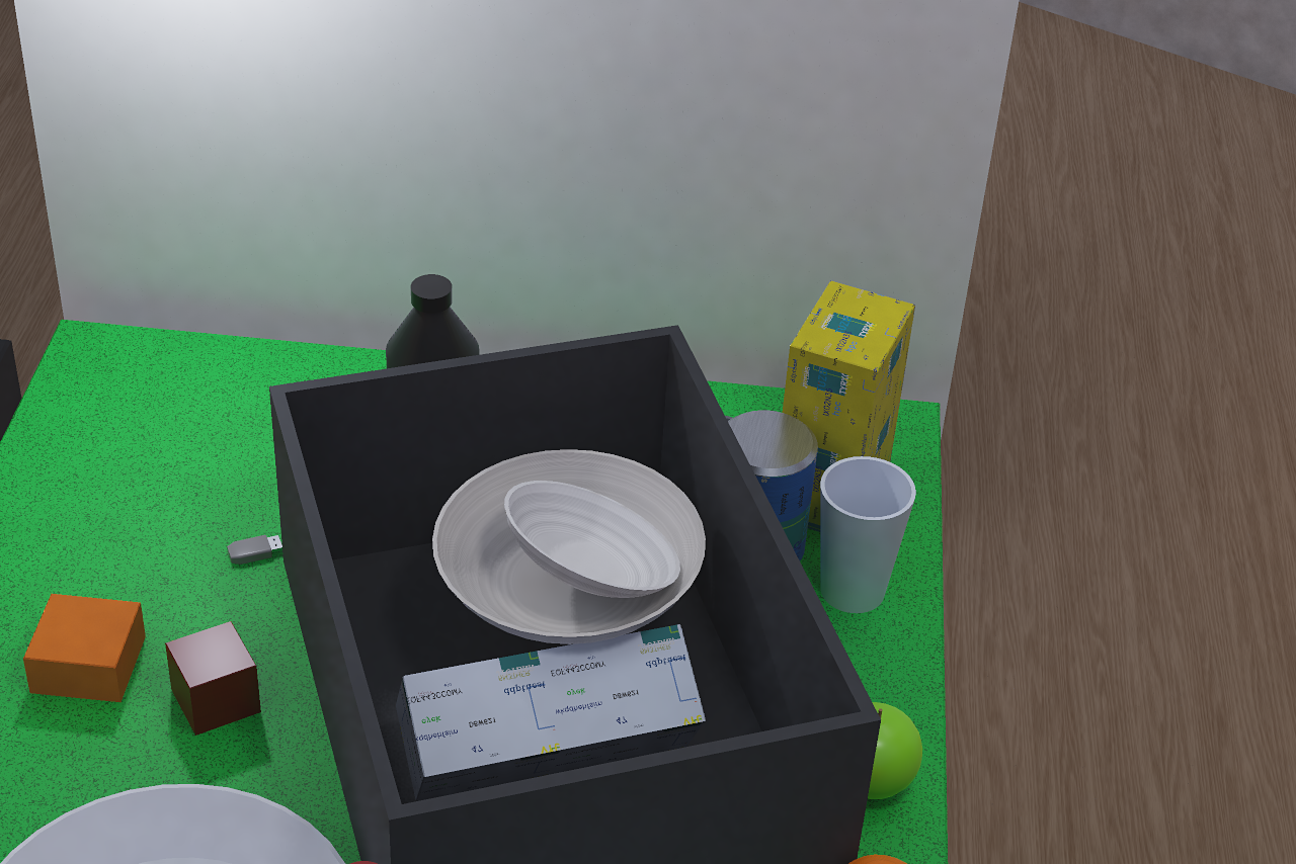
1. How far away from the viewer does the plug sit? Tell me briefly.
The plug sits 1.6 m from the camera.
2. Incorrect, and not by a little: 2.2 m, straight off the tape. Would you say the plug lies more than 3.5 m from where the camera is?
No.
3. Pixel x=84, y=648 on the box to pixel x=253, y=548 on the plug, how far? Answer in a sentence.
Measured in 3D, the distance from pixel x=84, y=648 on the box to pixel x=253, y=548 on the plug is 0.2 m.
